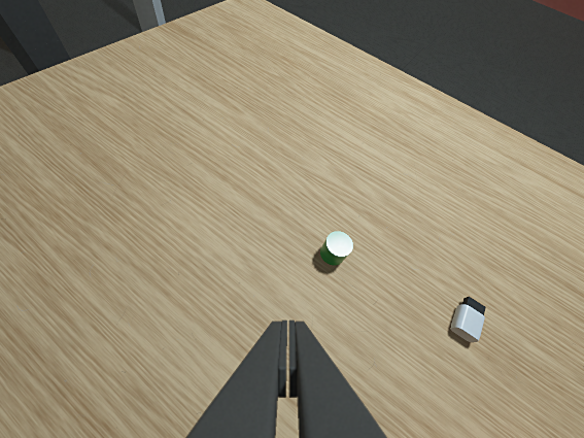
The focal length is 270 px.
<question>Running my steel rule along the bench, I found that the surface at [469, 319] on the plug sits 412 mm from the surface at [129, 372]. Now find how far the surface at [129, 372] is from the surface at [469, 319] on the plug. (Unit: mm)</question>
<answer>412 mm</answer>
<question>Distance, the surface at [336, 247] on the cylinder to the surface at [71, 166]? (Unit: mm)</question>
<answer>About 412 mm</answer>
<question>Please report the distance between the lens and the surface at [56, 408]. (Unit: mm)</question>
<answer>About 259 mm</answer>
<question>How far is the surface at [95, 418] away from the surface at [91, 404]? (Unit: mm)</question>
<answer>About 14 mm</answer>
